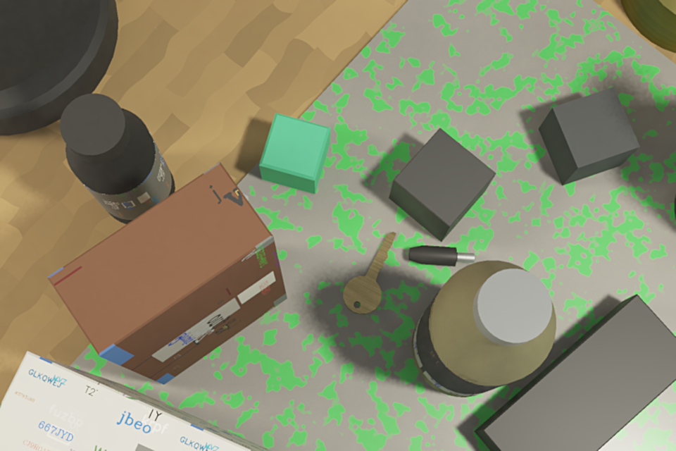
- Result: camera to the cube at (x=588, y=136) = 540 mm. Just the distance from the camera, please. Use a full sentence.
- The cube at (x=588, y=136) sits 540 mm from the camera.
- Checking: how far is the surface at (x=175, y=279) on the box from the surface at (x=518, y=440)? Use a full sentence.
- The surface at (x=175, y=279) on the box and the surface at (x=518, y=440) are 217 mm apart.
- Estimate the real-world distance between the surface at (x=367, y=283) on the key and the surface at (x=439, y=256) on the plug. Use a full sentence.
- The Euclidean distance from the surface at (x=367, y=283) on the key to the surface at (x=439, y=256) on the plug measures 43 mm.
